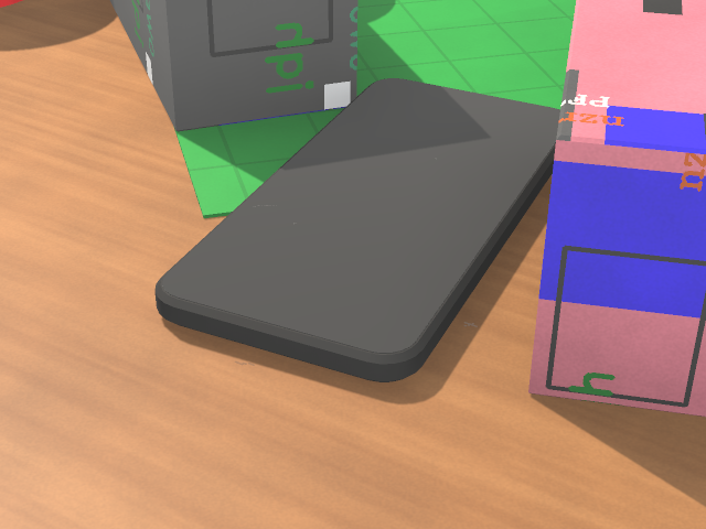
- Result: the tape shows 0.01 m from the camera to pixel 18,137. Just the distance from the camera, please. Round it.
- I think there's been a mix-up: it looks like 0.39 m, not 0.01 m.
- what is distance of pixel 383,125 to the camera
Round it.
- roughly 0.38 m
